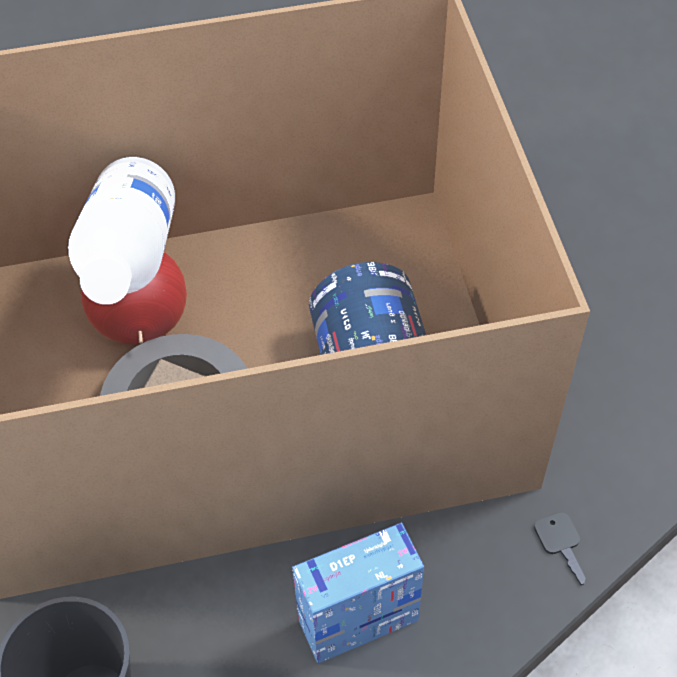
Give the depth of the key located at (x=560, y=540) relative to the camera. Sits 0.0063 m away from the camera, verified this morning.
That 0.0063 m doesn't fit this picture. I'd estimate 0.817 m.
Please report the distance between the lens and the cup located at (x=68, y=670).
roughly 0.765 m
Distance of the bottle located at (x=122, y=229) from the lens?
roughly 0.747 m
